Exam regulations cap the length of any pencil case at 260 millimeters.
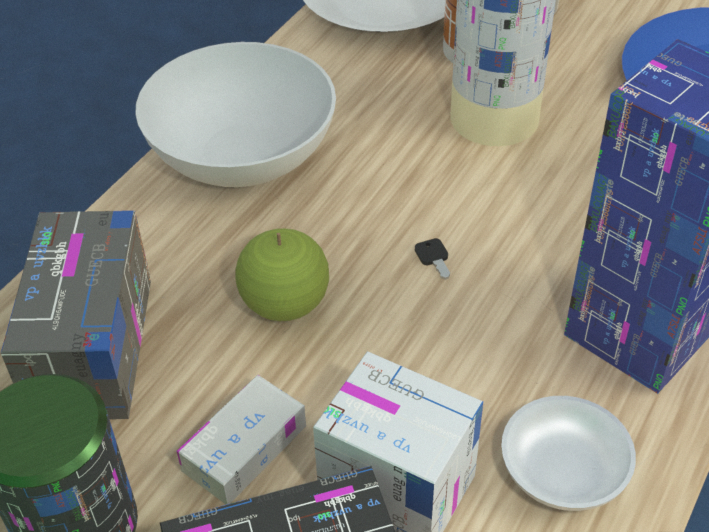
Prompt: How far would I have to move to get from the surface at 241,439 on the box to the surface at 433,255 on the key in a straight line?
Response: 221 millimeters

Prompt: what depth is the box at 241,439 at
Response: 675 millimeters

